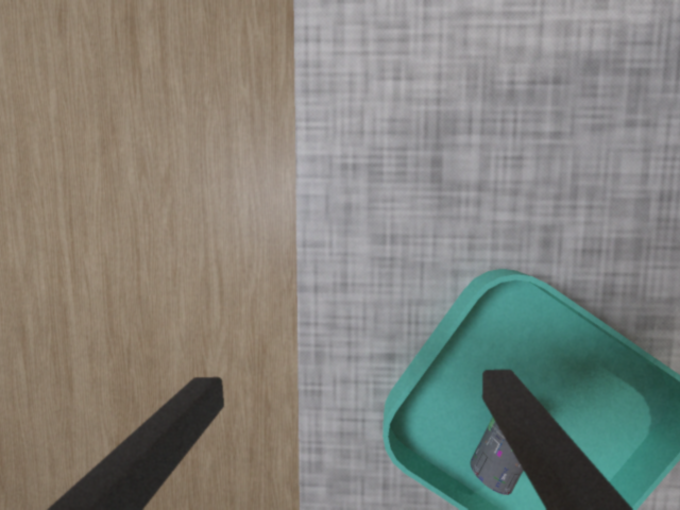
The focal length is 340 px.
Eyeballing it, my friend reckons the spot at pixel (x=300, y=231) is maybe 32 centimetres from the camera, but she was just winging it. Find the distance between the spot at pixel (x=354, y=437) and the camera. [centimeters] 27 centimetres
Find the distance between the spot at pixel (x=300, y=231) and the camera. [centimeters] 26 centimetres
